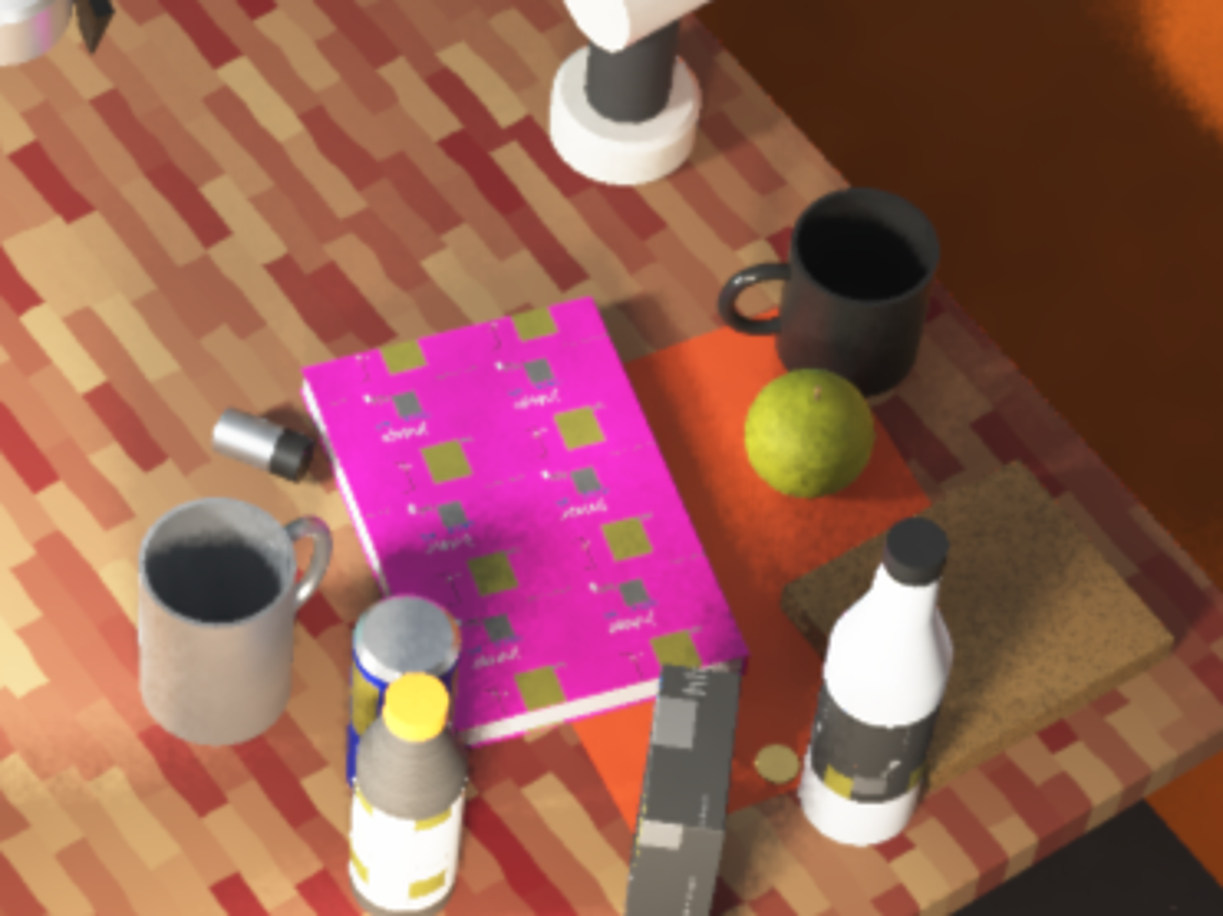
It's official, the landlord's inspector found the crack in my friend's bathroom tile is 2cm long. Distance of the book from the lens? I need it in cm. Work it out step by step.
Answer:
True size ~ 17.1 cm
Opposite edges: (376, 579), (663, 464)
Size in the image = sqrt((663 - 376)**2 + (579 - 464)**2) = 309 px
Focal length ~ 4690 px
Distance = focal length * true size / size in the image = 4690 * 17.1 / 309 = 259.5 cm
